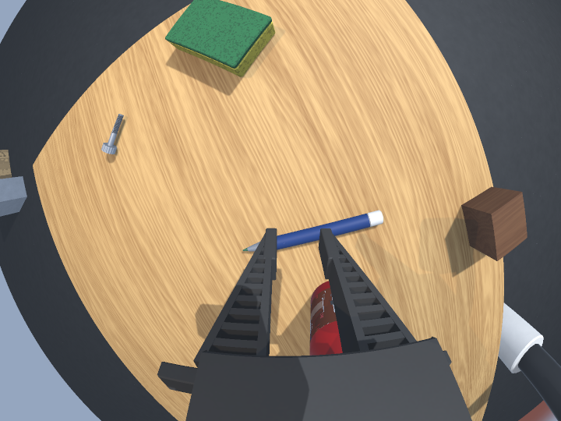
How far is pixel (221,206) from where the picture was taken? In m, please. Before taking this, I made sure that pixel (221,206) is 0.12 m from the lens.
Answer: 0.12 m
